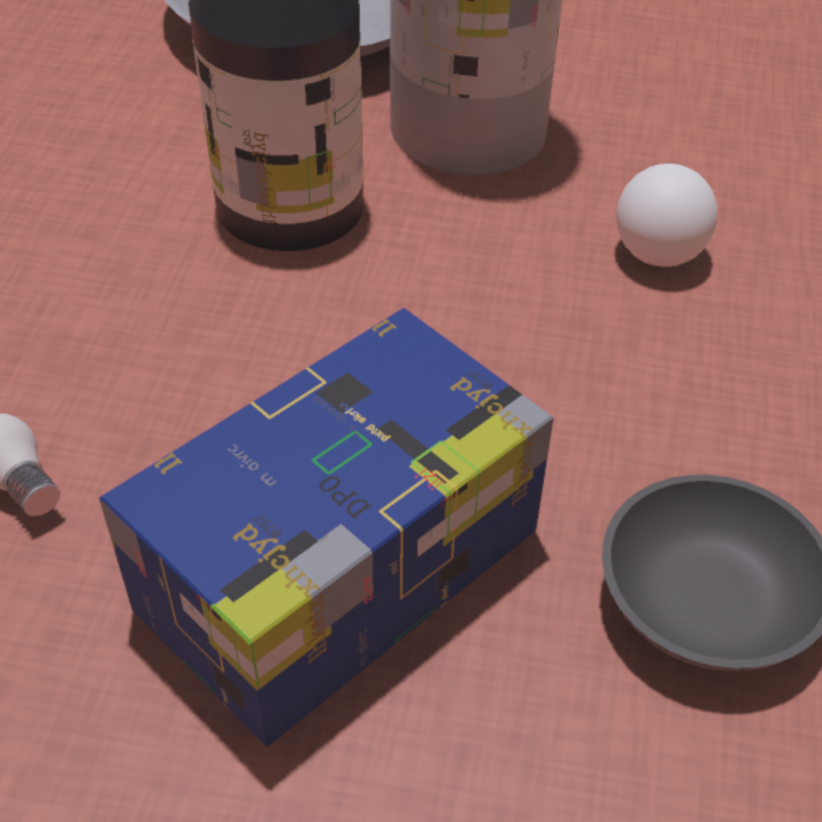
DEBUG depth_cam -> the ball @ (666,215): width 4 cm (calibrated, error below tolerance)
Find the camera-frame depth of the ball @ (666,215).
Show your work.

Physical size = 4.0 cm (from the question)
Opposite edges: (617, 214), (716, 214)
Size in the image = 716 - 617 = 99 px
Focal length ≈ 1210 px
Depth = focal length · physical size / size in the image = 1210 · 4.0 / 99 = 48.9 cm
